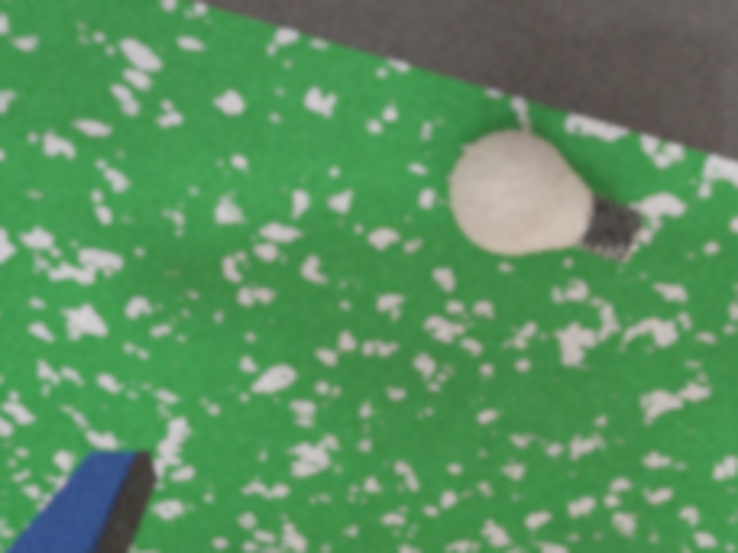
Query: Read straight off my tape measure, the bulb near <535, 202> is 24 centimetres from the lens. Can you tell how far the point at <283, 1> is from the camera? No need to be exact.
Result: 25 centimetres
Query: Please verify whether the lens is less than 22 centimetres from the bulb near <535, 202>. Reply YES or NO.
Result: NO
